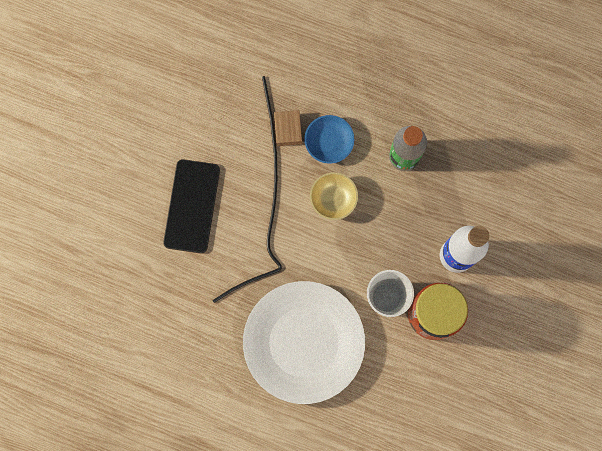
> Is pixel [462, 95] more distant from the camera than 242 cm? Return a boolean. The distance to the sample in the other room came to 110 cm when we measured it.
False
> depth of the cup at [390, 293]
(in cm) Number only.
173
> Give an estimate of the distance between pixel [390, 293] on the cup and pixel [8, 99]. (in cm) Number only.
76
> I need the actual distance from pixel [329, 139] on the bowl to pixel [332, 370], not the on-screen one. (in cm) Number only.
40
